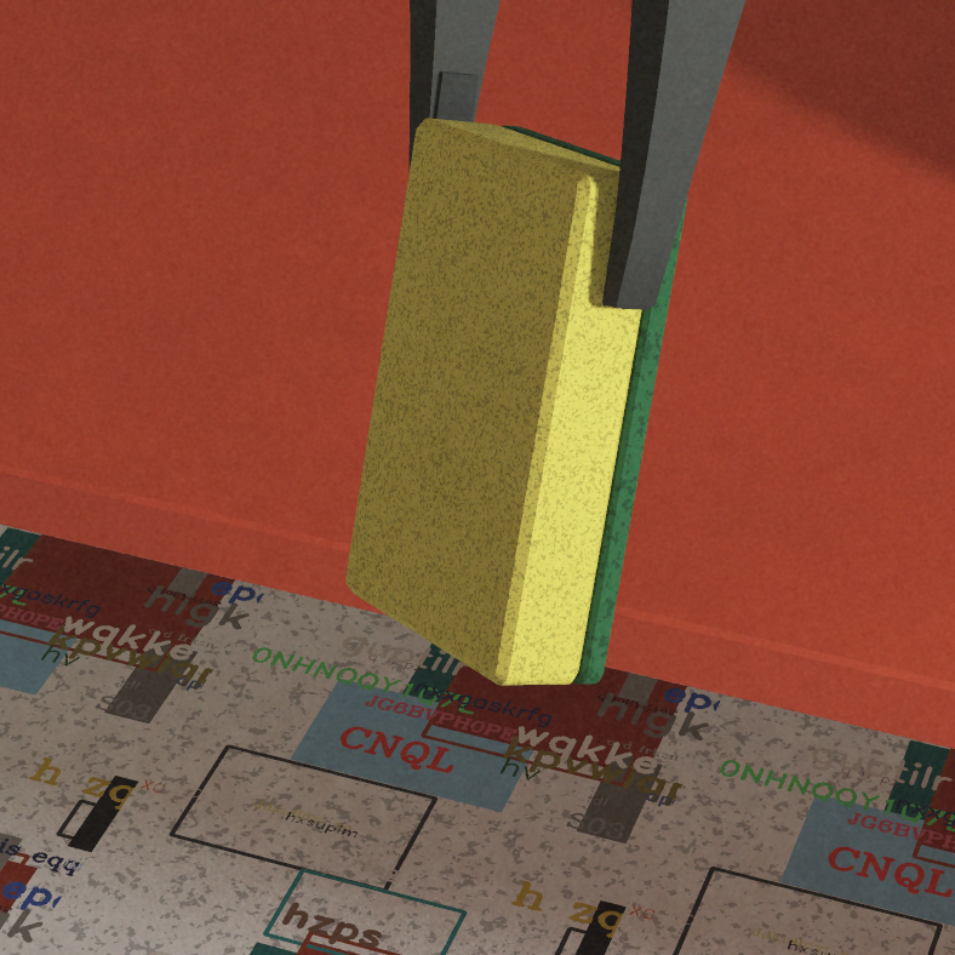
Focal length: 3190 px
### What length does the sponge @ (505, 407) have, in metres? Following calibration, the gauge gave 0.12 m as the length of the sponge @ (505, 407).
The longest visible dimension of the sponge @ (505, 407) is 0.12 m.

